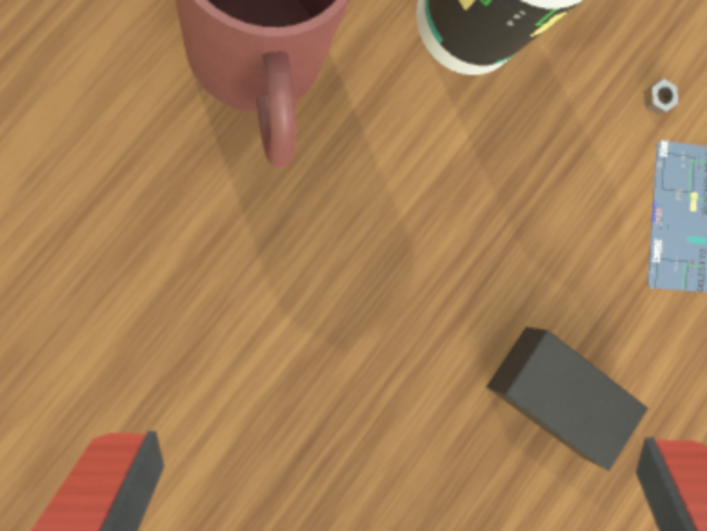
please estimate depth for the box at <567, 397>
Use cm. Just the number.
33.8
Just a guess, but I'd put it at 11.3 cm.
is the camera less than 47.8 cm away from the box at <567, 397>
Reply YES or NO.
YES
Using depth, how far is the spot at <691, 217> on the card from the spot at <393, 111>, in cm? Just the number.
18.8
